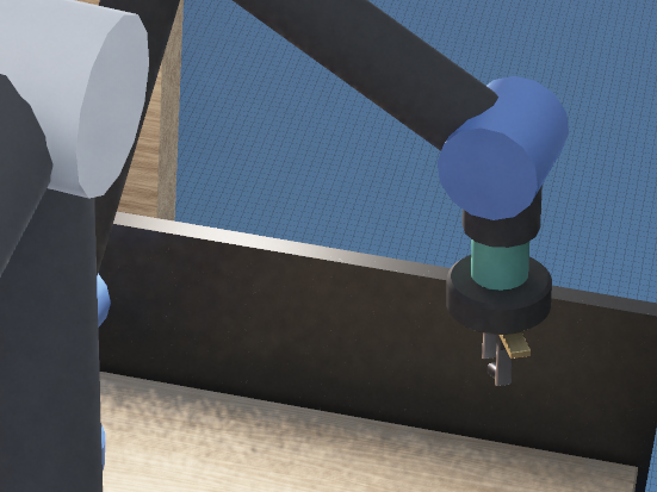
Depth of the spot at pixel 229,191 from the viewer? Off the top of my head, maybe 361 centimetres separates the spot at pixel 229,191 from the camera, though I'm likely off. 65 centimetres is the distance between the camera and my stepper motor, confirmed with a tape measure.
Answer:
around 403 centimetres
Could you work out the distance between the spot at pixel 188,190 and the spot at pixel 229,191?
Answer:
around 7 centimetres
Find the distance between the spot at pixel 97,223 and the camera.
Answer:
around 199 centimetres
